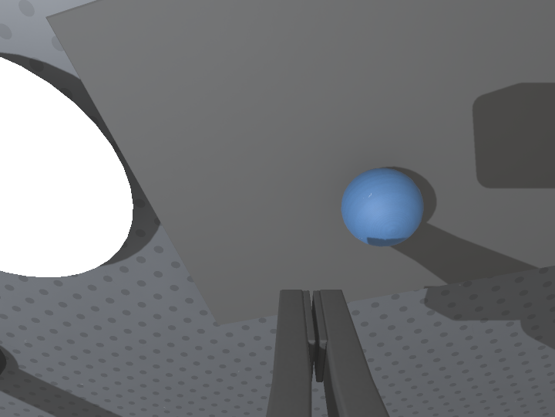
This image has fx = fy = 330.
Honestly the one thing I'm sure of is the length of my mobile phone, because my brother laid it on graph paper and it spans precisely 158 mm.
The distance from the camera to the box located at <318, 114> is 160 mm.
